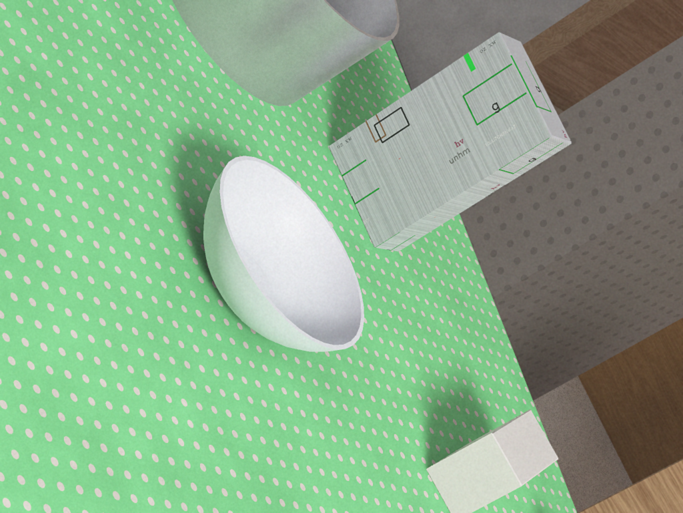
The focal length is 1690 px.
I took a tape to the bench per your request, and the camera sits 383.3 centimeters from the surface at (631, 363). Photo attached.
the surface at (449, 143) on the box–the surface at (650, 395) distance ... 276.1 centimeters
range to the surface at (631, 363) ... 383.3 centimeters
